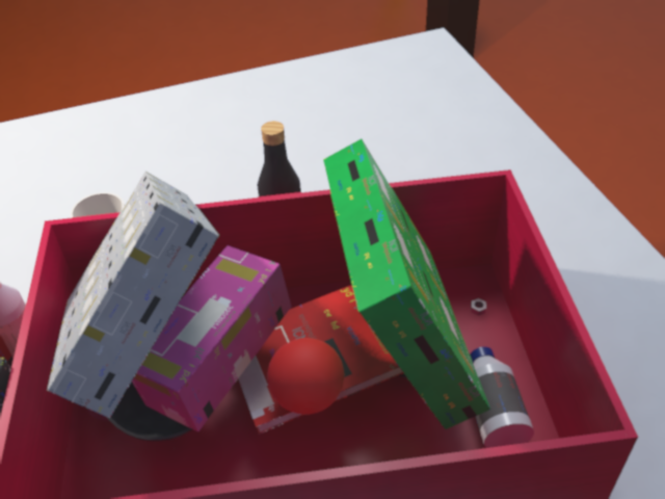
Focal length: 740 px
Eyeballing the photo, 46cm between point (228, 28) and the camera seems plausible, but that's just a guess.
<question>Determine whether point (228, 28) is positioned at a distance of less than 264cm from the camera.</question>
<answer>no</answer>
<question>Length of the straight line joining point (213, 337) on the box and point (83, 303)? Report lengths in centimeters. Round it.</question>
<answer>about 14cm</answer>
